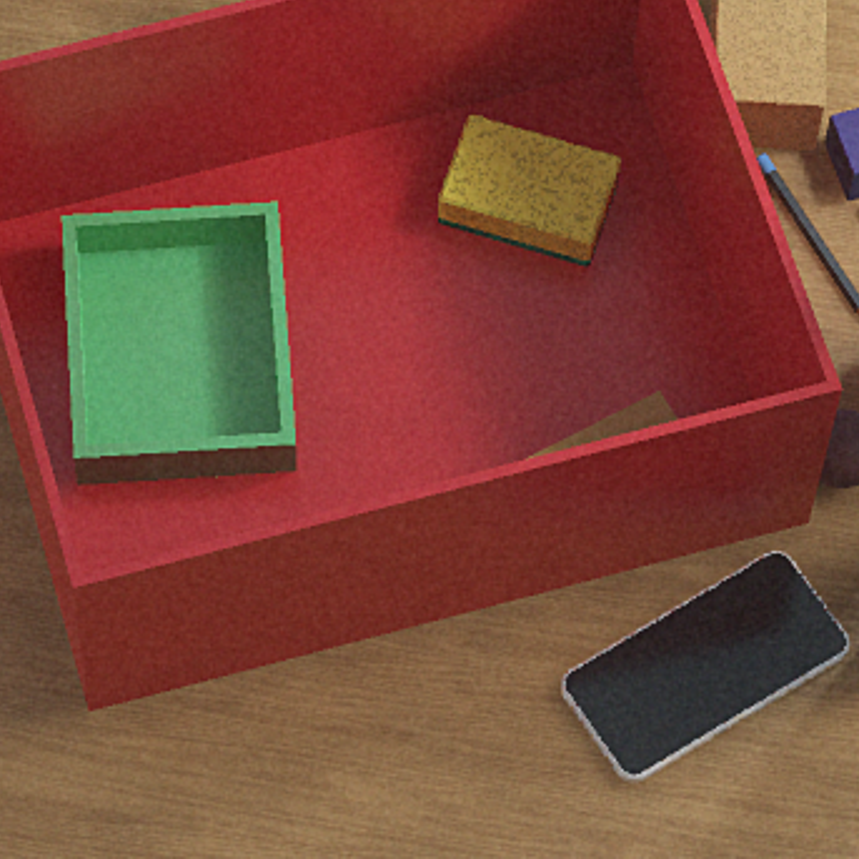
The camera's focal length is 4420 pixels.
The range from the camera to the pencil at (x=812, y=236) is 2.45m.
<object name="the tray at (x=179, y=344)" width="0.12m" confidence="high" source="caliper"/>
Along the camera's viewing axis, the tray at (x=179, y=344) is 2.37m out.
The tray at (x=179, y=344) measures 0.12m across.
